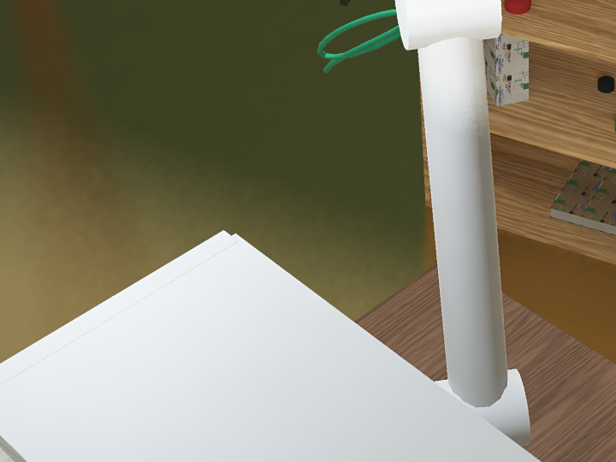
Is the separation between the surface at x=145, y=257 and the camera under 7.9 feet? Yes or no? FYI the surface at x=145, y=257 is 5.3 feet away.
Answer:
Yes.
